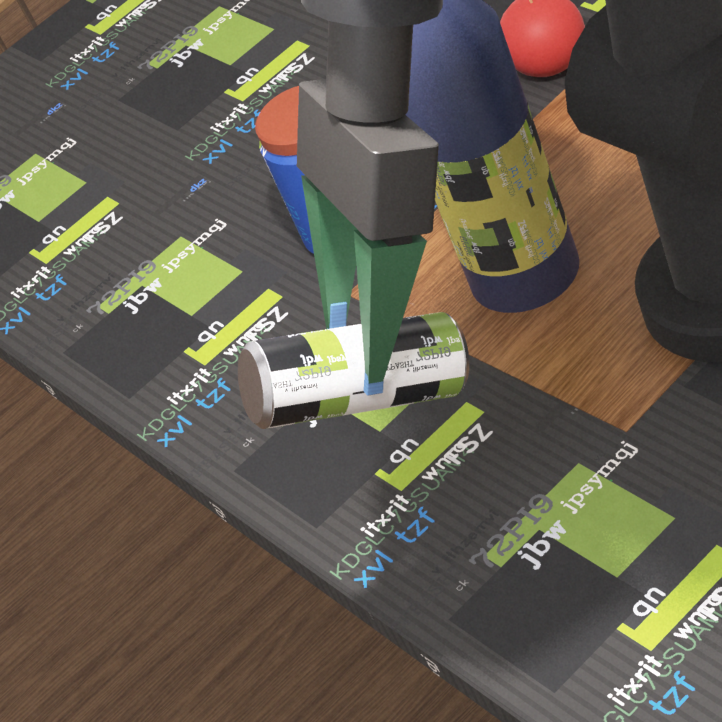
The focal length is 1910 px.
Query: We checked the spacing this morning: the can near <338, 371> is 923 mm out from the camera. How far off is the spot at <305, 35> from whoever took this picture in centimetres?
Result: That's 148.6cm.
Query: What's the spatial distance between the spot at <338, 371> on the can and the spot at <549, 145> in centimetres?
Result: It comes to 42.6cm.
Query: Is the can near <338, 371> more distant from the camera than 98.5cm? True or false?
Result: false
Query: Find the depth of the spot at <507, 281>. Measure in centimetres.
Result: That's 117.5cm.
